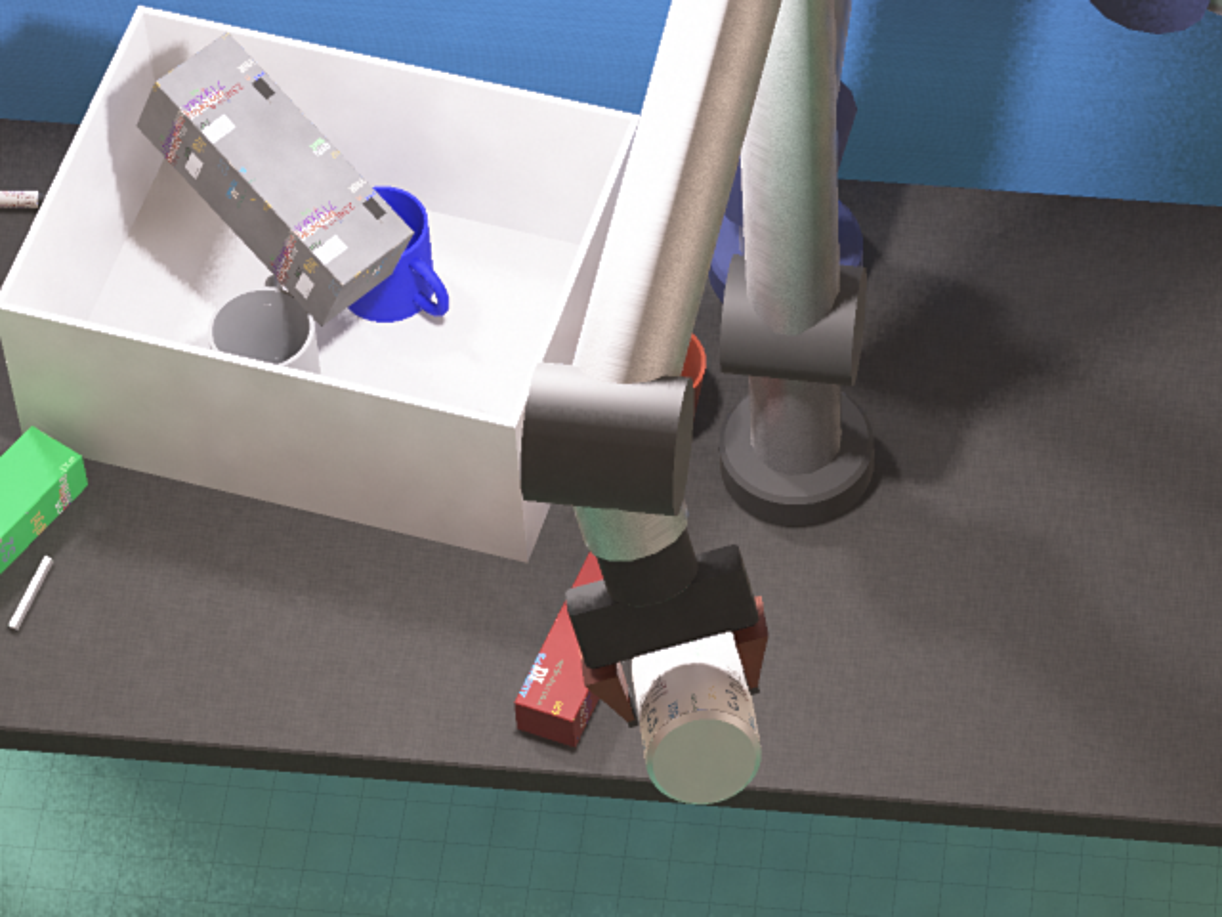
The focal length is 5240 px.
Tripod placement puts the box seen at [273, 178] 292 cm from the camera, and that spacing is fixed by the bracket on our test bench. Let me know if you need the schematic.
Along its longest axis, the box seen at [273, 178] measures 16 cm.
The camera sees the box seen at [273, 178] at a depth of 292 cm.
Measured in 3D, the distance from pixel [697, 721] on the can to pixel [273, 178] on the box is 55 cm.
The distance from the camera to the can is 252 cm.
